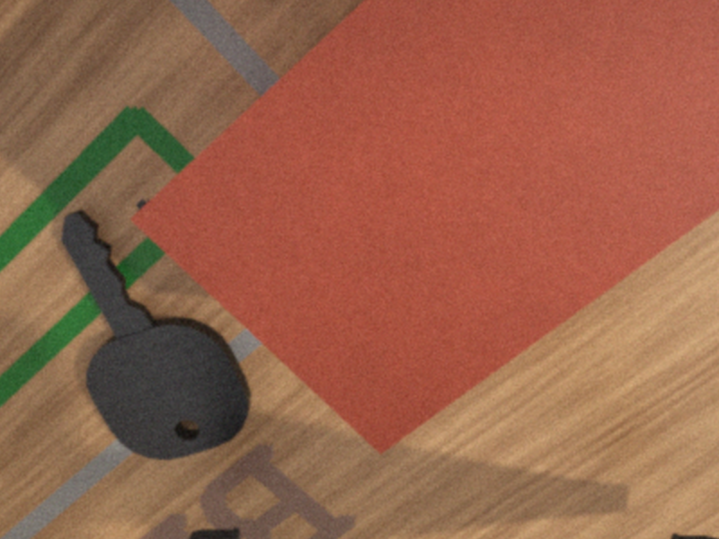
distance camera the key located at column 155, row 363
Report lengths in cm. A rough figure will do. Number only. 10
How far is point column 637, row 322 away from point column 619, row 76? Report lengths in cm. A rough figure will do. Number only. 6
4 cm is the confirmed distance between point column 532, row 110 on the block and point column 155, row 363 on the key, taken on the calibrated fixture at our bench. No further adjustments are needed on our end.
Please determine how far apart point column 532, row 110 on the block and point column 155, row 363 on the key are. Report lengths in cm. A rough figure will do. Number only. 4
